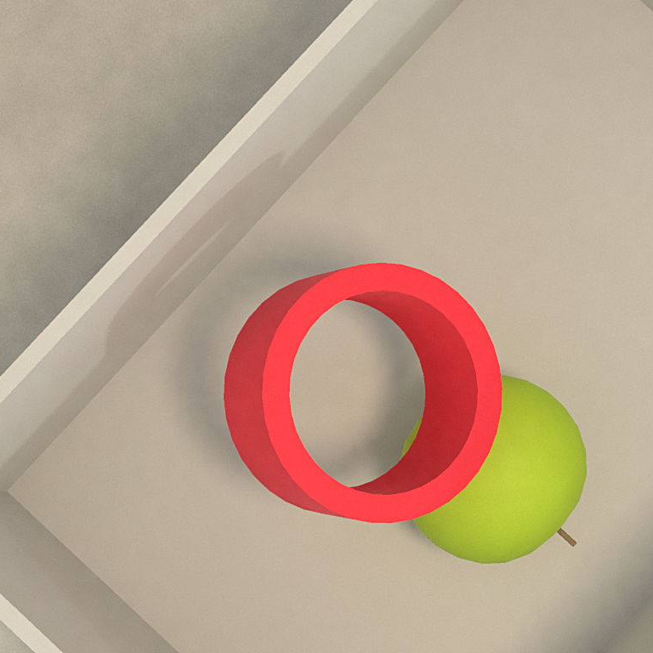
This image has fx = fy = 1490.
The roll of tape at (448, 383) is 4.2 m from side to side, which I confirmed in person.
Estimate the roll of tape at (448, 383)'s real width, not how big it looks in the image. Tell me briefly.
It looks closer to 4.2 inches, so I'd double-check that 4.2 m.
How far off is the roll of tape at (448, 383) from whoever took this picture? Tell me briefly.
Close to 23.2 inches.
